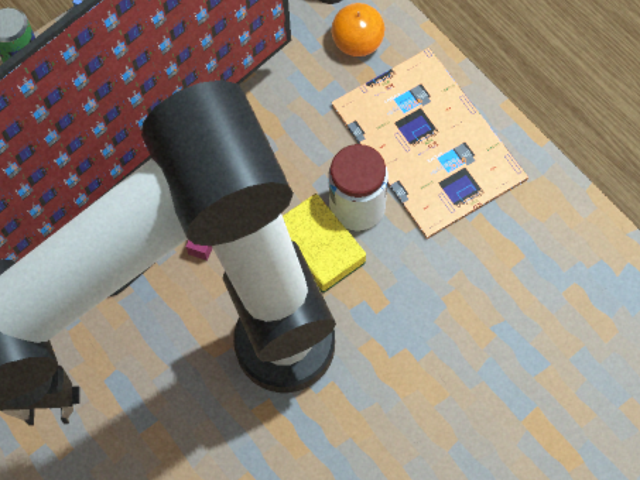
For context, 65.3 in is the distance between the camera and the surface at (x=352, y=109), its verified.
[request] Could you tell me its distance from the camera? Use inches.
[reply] The z-distance from the camera to the surface at (x=352, y=109) is 65.3 in.
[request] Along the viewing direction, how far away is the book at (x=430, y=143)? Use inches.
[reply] The depth of the book at (x=430, y=143) is 64.4 in.
